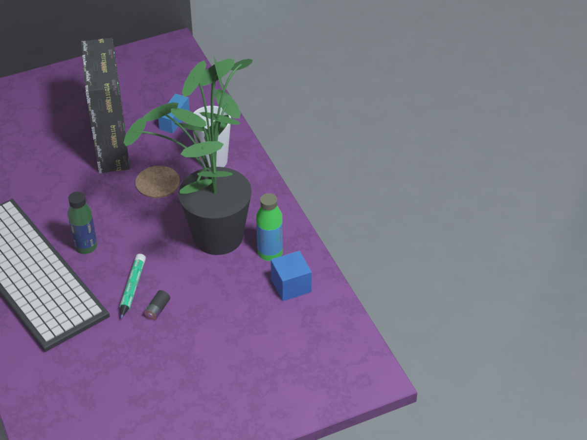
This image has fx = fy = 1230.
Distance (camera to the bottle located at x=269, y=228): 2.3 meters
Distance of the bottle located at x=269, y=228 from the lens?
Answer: 2.3 meters
